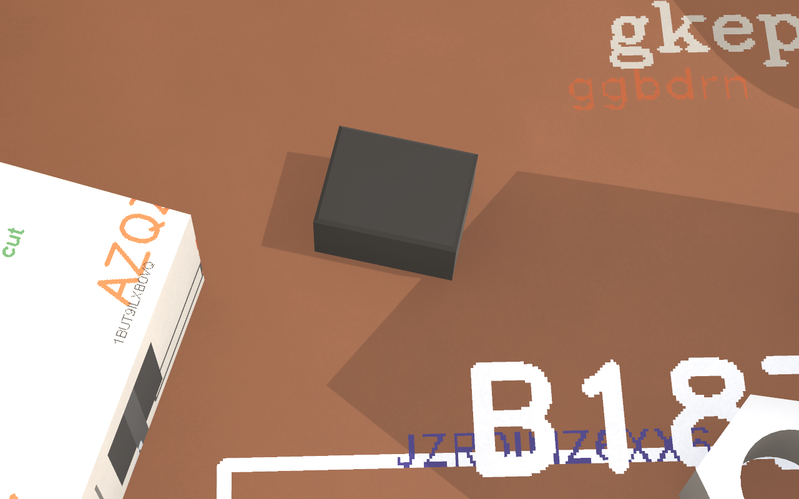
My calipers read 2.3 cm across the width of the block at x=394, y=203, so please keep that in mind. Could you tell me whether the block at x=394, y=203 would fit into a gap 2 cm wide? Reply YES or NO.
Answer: NO
